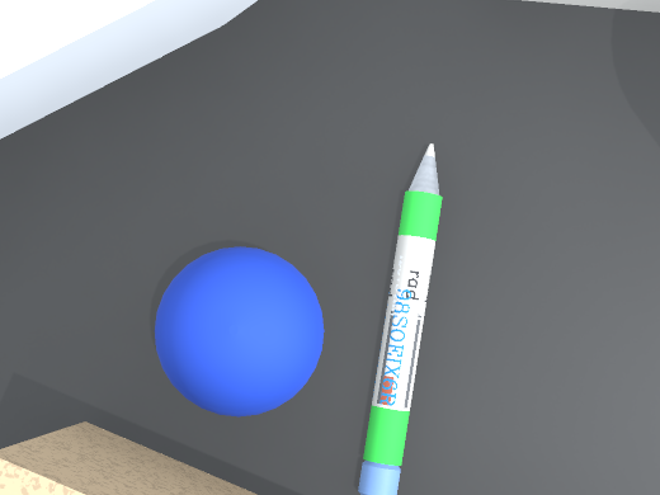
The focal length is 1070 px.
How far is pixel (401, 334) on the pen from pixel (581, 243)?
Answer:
Roughly 51mm.
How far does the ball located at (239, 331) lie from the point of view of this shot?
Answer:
Roughly 220mm.
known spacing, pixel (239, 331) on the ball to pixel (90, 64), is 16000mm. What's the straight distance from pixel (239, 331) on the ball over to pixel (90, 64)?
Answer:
16000mm can't be right. It looks like about 74mm.
